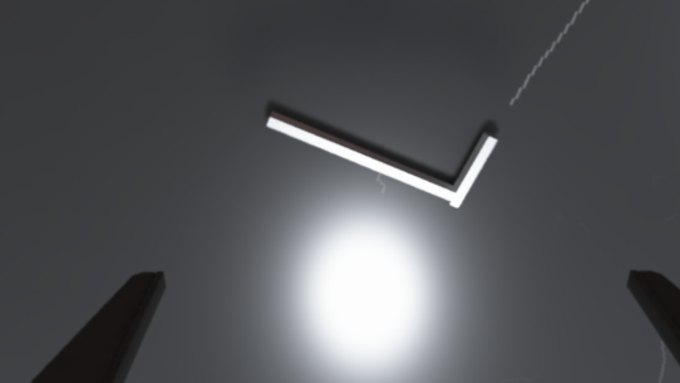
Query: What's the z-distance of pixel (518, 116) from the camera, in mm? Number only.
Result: 194
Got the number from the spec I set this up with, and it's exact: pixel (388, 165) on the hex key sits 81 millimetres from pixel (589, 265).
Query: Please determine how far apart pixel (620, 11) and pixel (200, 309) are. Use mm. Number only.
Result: 166
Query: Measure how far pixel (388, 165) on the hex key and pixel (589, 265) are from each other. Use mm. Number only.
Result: 81
